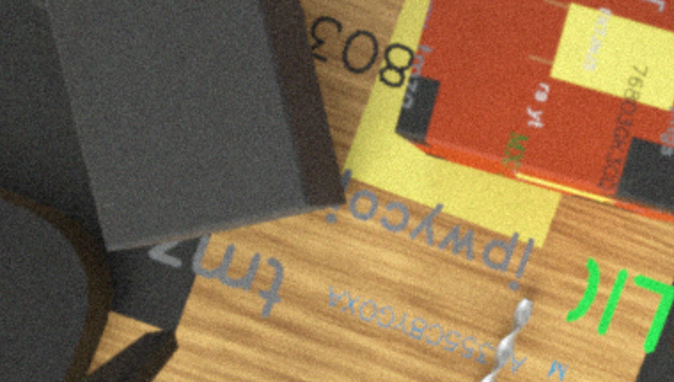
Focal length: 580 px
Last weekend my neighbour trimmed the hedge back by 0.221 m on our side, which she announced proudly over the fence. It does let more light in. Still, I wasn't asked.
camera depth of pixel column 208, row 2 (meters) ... 0.148
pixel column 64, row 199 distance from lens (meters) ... 0.198
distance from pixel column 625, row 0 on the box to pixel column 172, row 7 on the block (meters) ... 0.102
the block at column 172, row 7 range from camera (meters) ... 0.15
